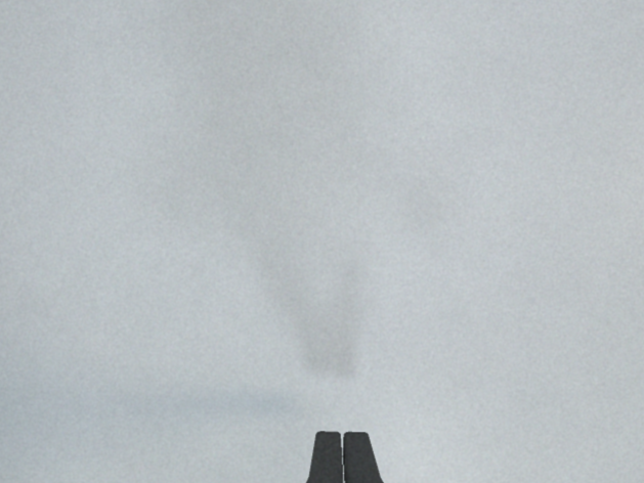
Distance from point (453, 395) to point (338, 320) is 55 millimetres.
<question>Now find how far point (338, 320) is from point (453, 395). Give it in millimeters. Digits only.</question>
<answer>55</answer>
